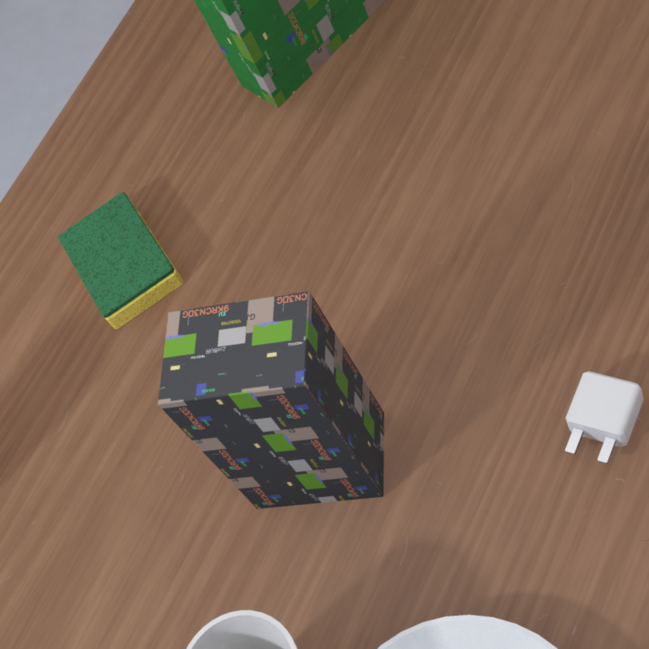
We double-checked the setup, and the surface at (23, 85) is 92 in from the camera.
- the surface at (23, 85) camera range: 92 in
